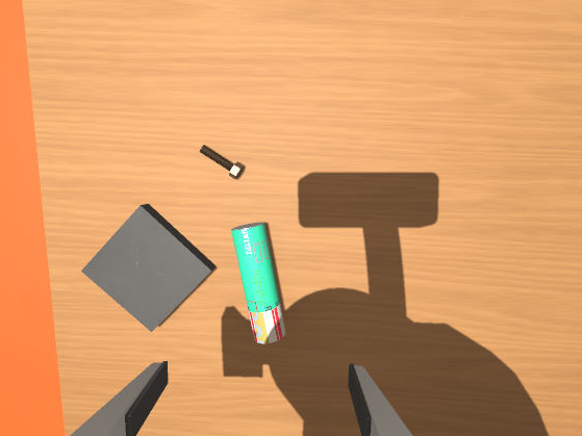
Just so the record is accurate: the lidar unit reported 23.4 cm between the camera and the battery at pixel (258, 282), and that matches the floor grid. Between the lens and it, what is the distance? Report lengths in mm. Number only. 234
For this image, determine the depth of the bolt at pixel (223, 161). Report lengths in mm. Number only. 239
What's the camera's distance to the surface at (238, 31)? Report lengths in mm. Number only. 235
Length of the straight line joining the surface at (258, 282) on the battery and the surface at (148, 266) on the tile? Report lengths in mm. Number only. 89
